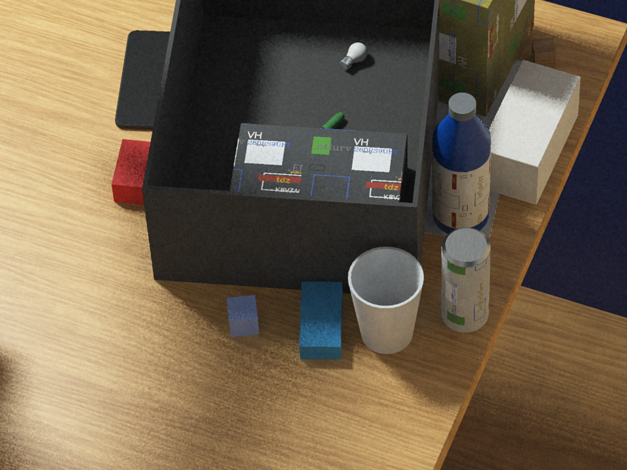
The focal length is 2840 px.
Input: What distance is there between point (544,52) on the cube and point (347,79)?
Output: 0.24 m.
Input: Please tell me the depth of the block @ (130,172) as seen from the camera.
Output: 3.28 m.
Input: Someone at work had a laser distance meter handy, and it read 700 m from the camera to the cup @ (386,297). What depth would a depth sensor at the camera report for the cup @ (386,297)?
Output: It looks closer to 3.17 m, so I'd double-check that 700 m.
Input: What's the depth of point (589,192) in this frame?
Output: 4.11 m.
